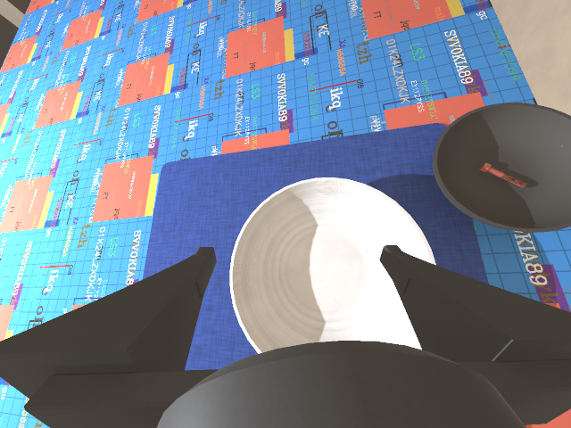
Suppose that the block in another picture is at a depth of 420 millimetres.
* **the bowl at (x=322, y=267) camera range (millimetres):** 216
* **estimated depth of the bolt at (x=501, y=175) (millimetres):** 194
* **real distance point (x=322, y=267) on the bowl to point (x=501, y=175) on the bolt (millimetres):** 194
